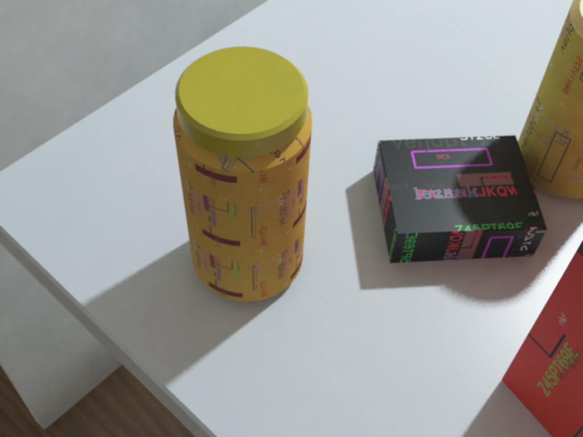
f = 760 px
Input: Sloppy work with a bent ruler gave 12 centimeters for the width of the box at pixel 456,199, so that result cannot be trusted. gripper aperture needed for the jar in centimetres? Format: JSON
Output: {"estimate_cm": 6.2}
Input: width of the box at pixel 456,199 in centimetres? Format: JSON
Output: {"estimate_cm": 9.3}
